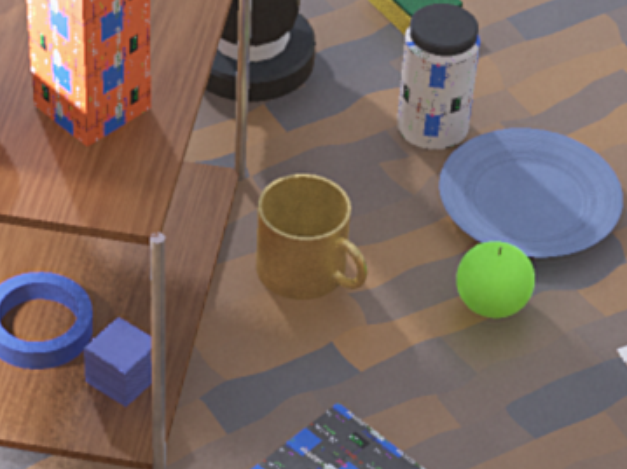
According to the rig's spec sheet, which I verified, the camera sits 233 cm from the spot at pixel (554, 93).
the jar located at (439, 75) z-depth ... 218 cm.
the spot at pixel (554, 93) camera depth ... 233 cm.
